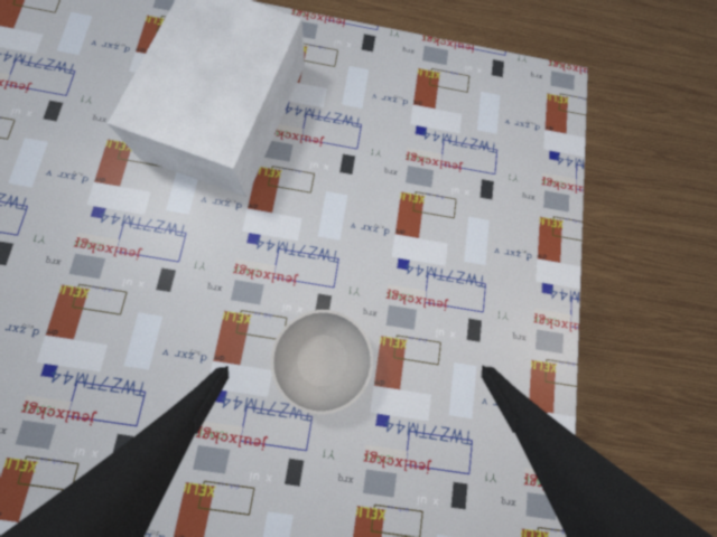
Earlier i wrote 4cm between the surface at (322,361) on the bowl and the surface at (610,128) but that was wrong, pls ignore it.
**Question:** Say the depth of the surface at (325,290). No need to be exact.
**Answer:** 46cm

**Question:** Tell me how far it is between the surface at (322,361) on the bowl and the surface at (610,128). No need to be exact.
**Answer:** 162cm

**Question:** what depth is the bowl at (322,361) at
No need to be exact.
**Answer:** 44cm

